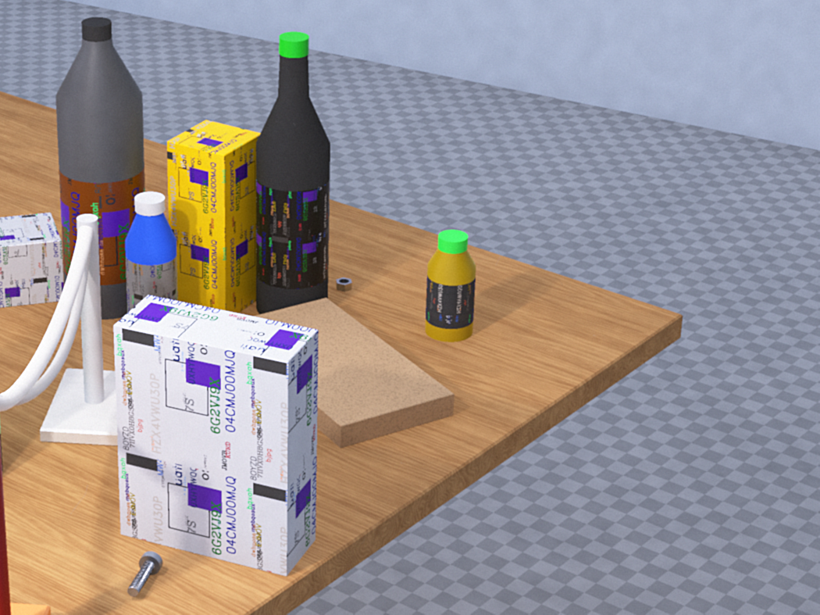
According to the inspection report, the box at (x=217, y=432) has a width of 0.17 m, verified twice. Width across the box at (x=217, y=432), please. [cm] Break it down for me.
Actual span ≈ 17.0 cm (as stated)
So the width is 17.0 cm.
